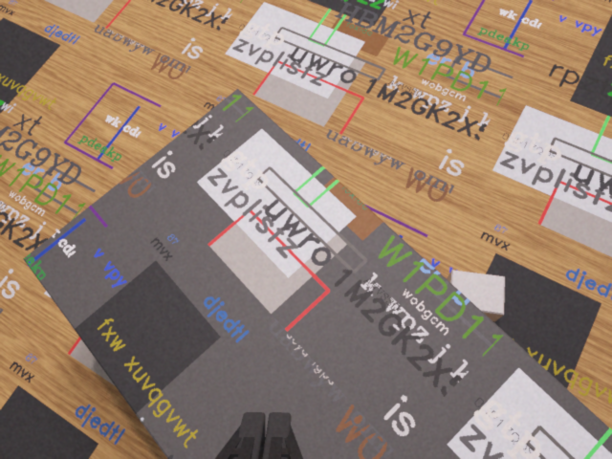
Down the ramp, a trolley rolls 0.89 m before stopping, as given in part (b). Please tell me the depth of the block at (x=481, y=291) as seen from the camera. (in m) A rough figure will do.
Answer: Around 0.29 m.
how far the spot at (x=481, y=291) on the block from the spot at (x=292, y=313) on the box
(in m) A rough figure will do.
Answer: Around 0.12 m.
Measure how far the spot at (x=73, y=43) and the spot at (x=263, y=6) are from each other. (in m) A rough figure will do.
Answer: Around 0.15 m.
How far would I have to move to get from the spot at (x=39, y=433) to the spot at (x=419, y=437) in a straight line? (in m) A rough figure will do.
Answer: Around 0.23 m.
